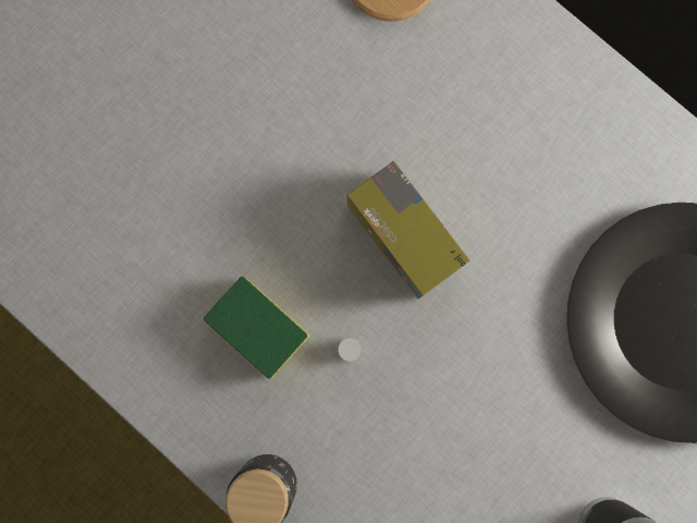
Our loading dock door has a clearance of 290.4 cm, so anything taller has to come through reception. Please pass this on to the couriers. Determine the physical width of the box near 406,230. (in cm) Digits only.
6.6

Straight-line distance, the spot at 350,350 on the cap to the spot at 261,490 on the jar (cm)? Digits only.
18

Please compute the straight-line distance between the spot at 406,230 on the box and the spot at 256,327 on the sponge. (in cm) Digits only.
19.2

